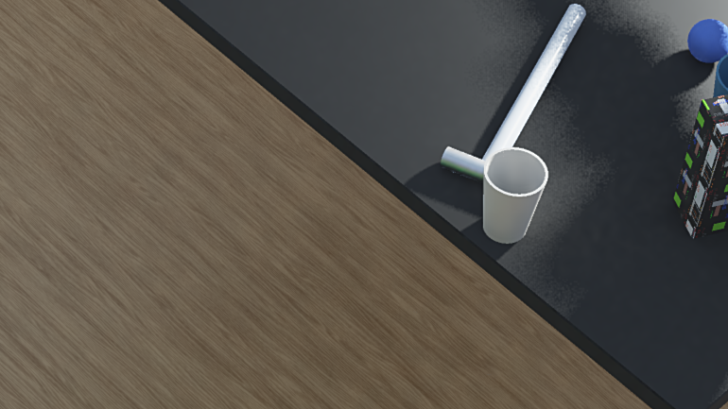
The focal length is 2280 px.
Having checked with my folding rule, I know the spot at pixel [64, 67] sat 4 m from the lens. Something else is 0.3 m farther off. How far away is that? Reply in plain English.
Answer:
That would be 4.3 m.
